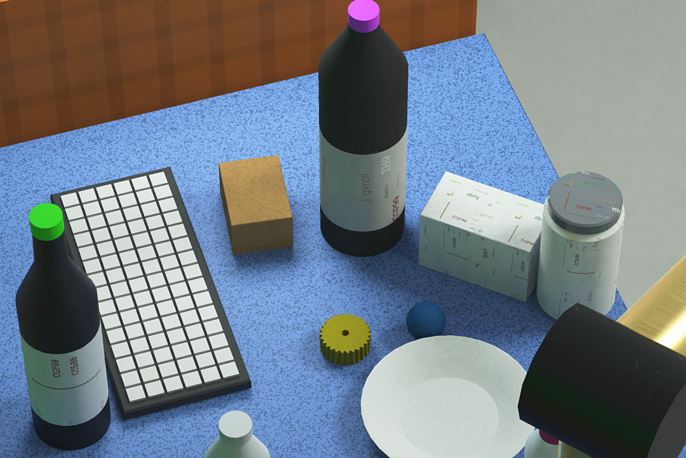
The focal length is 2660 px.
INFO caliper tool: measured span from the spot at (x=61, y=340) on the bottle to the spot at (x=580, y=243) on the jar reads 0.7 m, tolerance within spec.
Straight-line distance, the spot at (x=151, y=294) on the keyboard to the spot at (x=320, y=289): 0.2 m.
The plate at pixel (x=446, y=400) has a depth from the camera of 3.6 m.
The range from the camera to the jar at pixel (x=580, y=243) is 3.5 m.
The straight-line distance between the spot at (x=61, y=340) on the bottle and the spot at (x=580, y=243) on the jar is 0.7 m.
